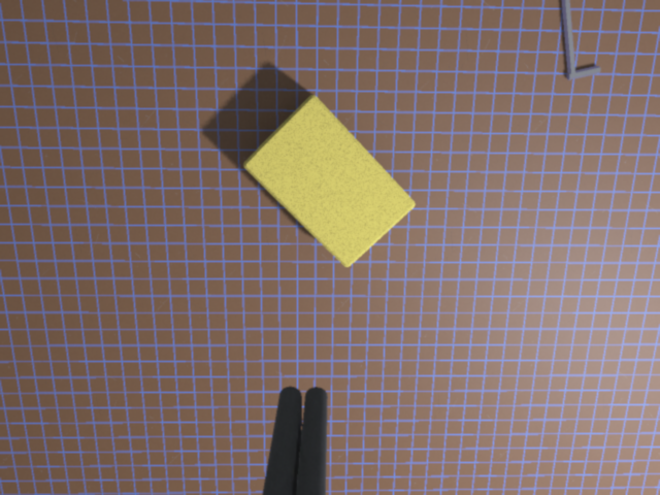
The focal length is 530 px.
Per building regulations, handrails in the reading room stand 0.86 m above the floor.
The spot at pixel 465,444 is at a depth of 0.49 m.
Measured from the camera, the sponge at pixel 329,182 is 0.38 m away.
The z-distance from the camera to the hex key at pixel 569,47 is 0.4 m.
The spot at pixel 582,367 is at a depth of 0.48 m.
